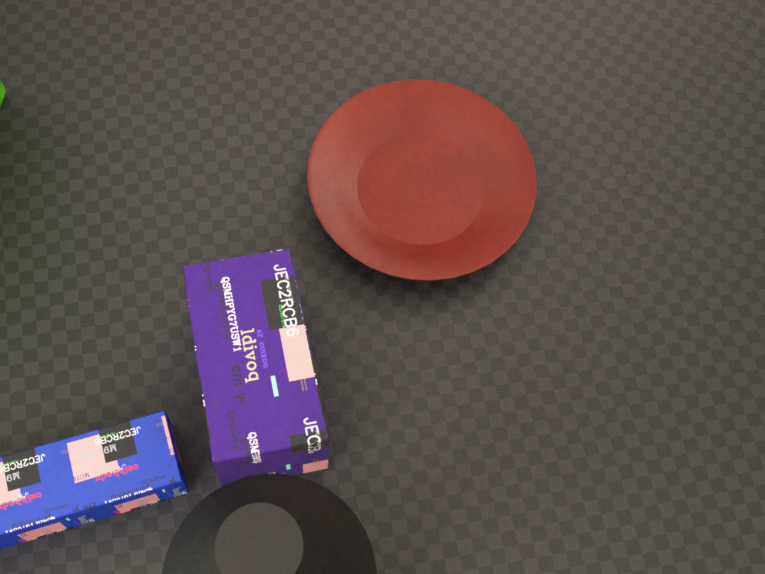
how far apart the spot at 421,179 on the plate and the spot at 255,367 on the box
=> Approx. 21.6 centimeters
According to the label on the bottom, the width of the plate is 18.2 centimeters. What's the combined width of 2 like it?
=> 36.4 centimeters
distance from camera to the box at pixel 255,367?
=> Approx. 68.4 centimeters
